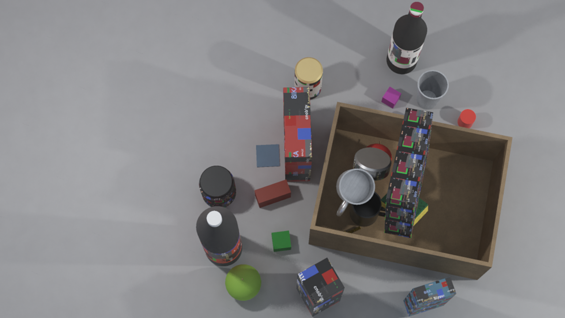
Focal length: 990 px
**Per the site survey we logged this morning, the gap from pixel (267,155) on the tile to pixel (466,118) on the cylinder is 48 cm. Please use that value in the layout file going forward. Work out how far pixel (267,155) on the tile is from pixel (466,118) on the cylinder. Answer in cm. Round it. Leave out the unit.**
48

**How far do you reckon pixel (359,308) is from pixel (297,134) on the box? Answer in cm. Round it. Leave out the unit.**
43

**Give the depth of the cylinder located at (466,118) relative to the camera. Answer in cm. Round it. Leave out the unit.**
234

